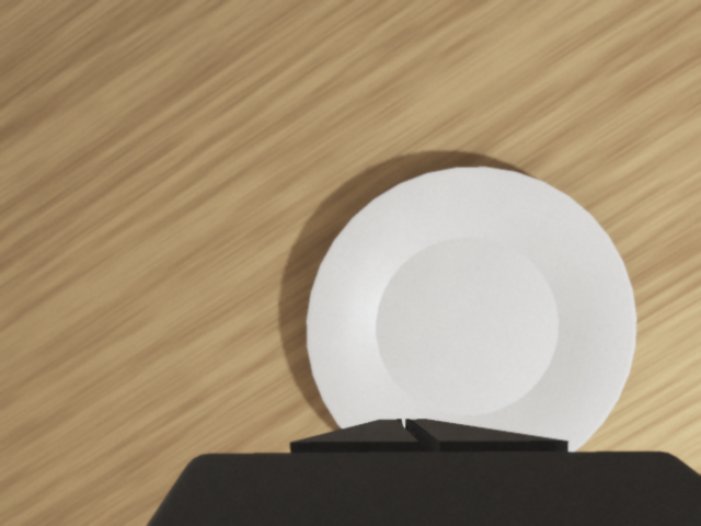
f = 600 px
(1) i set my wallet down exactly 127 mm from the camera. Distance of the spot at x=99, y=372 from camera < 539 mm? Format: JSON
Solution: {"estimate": true}
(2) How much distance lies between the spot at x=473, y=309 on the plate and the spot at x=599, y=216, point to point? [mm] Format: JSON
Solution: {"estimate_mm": 115}
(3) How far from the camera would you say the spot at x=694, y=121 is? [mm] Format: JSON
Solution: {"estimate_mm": 434}
